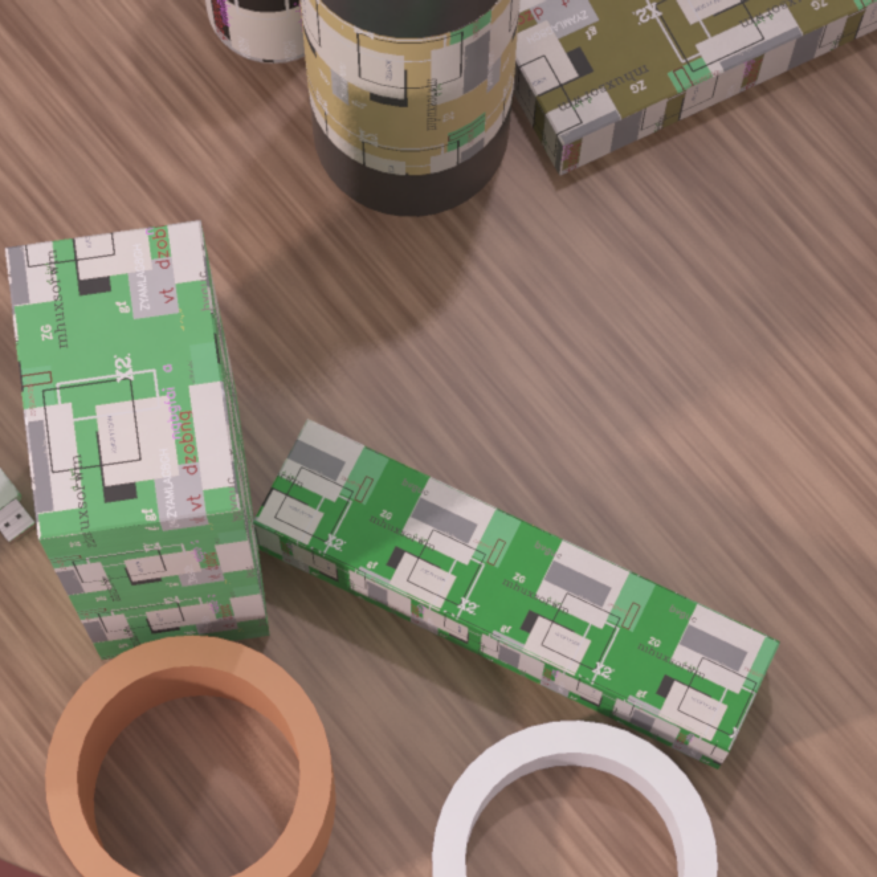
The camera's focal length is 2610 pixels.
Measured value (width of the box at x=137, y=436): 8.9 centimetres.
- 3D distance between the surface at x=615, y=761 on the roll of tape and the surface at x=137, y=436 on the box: 28.9 centimetres
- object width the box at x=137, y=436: 8.9 centimetres
